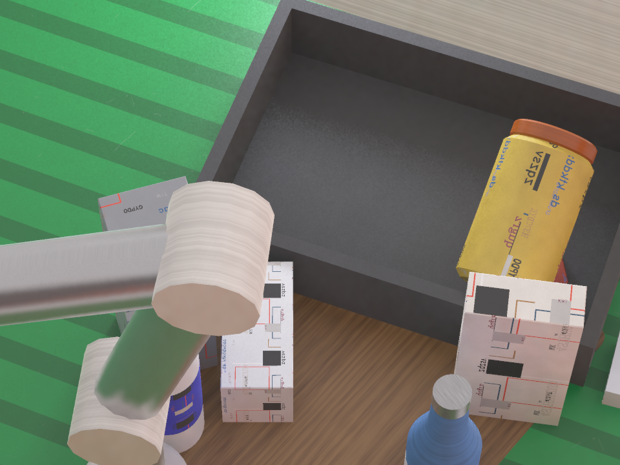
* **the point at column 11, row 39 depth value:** 2.01 m
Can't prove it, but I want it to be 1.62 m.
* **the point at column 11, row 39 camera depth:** 2.01 m
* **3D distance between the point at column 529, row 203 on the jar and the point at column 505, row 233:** 0.03 m
